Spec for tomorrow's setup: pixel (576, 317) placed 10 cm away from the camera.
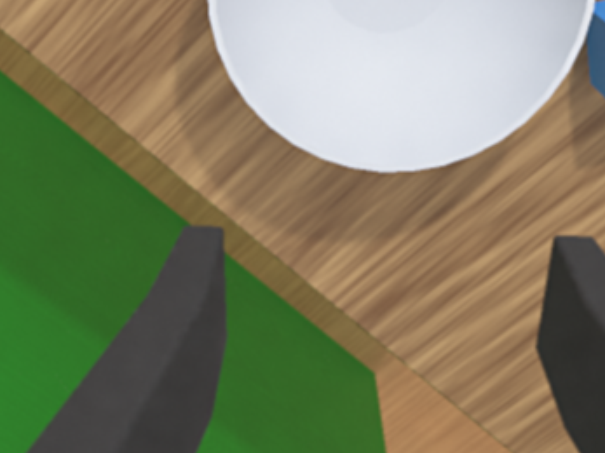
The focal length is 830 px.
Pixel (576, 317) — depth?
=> 11.4 cm
